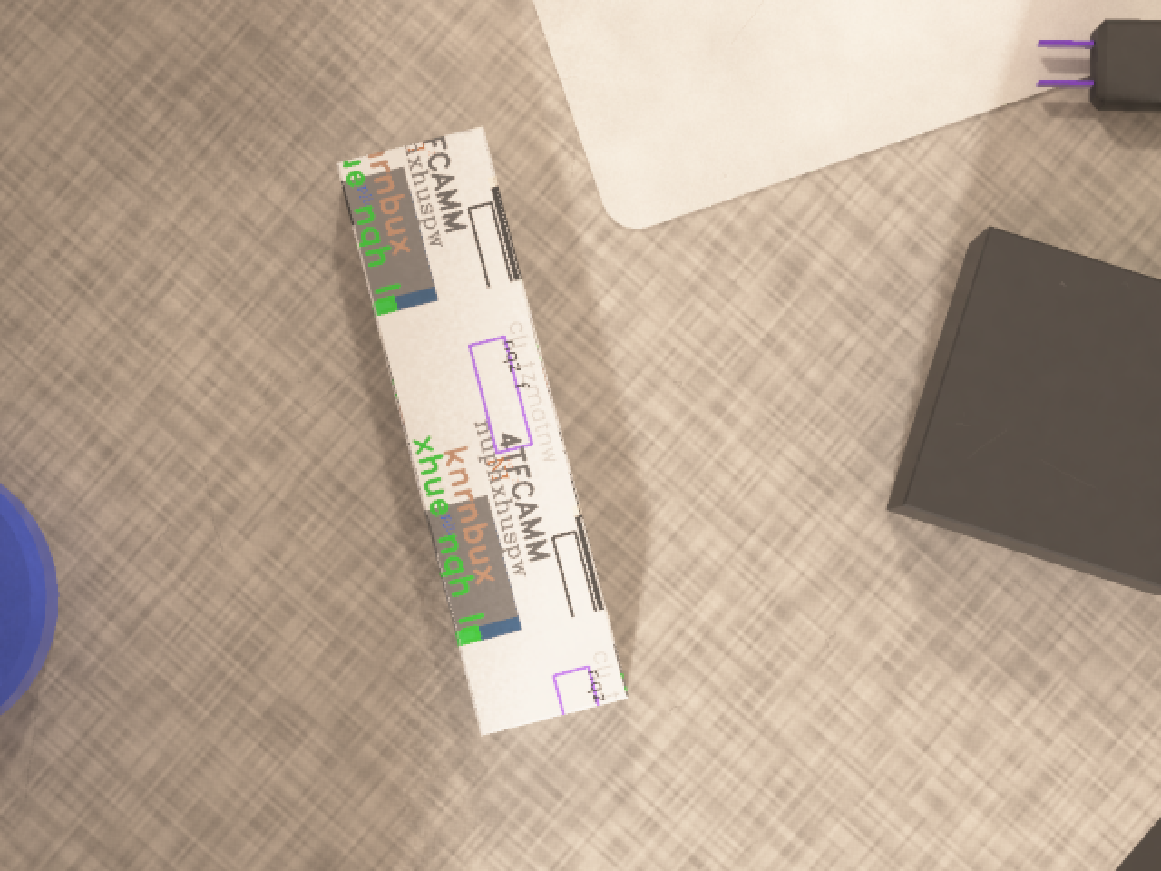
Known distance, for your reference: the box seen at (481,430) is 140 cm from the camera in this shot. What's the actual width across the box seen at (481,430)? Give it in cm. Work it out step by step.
Distance = 140.0 cm (as stated)
Endpoints: (408, 449), (556, 412)
Size in pixels = √((556 − 408)² + (449 − 412)²) = 153 px
Focal length ≈ 3500 px
True size = distance × size in pixels / focal length = 140.0 × 153 / 3500 = 6.1 cm
